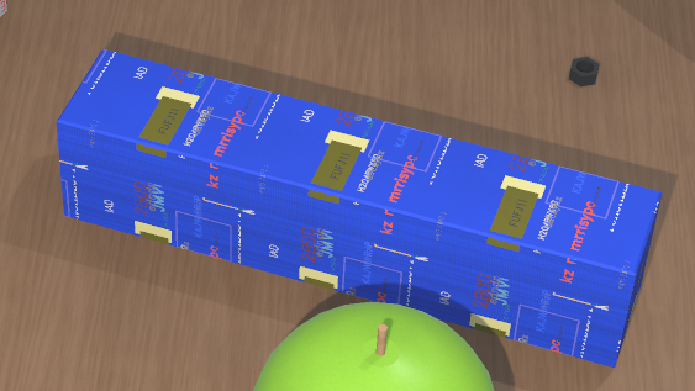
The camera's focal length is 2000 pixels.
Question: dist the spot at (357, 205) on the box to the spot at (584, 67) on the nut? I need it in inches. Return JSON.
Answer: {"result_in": 5.7}

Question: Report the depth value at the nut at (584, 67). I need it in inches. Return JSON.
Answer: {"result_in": 28.4}

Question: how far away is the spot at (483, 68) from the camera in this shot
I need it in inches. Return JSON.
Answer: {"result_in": 28.4}

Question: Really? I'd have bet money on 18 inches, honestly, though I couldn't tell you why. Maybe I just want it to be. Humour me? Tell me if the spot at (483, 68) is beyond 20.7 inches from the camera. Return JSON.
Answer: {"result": true}

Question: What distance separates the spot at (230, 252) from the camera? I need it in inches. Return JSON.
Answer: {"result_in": 25.4}

